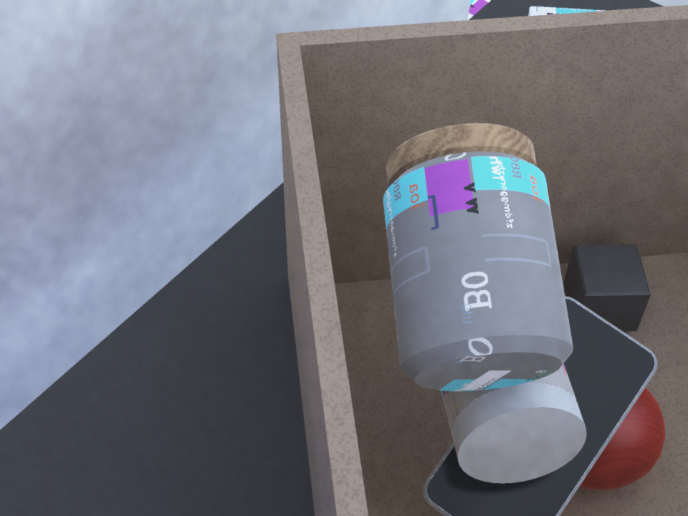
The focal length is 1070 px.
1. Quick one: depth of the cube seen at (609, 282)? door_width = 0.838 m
About 0.708 m.
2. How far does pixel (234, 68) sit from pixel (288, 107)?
About 0.298 m.
